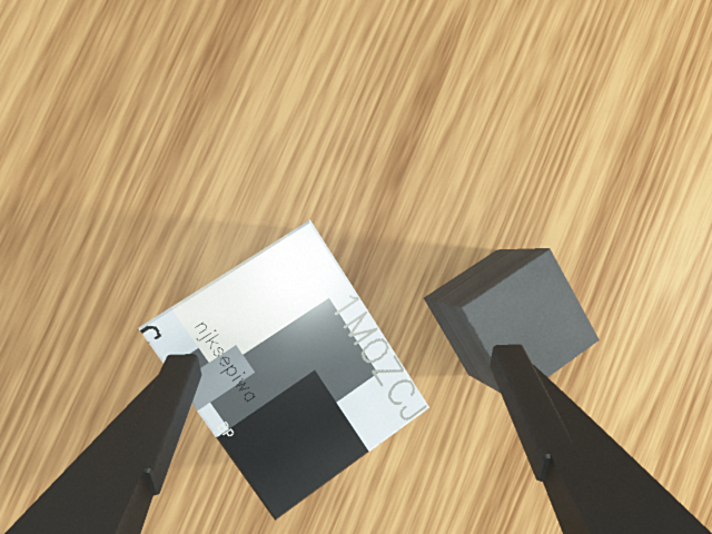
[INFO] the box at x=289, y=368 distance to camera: 0.13m
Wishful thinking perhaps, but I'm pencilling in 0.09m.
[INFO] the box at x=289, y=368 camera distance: 0.13m
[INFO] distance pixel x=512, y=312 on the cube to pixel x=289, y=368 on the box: 0.07m
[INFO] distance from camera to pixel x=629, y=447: 0.19m
